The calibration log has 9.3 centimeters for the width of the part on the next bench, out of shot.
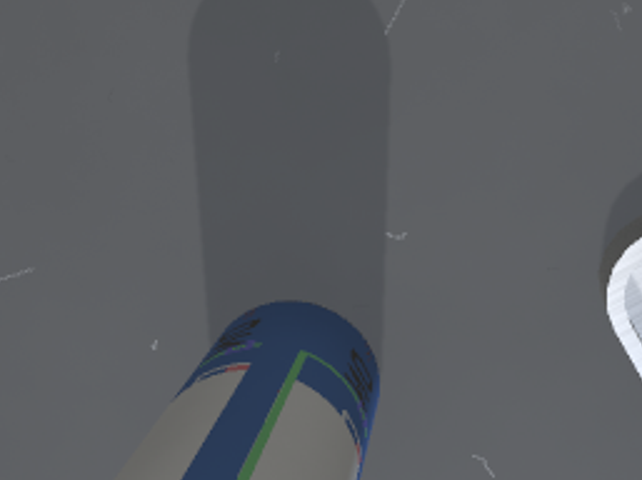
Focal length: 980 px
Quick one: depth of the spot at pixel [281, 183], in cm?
29.6 centimeters
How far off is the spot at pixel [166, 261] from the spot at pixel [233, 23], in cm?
7.4 centimeters
